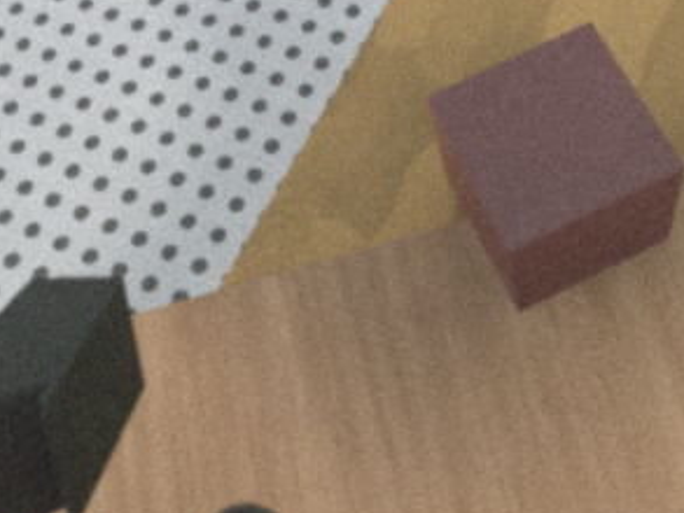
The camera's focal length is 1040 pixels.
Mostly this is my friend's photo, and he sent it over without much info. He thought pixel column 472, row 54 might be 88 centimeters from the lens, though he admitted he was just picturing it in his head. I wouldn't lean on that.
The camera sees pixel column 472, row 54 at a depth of 20 centimeters.
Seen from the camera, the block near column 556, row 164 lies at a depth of 16 centimeters.
